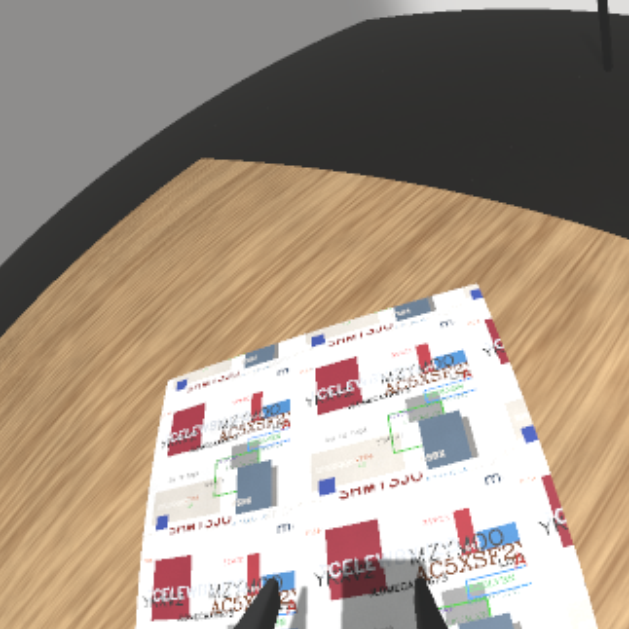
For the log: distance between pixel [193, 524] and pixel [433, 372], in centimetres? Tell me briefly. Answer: Just about 14.7 cm.
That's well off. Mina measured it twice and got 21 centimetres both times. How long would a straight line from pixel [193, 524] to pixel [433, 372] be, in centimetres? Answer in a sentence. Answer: You said it's 21 cm.
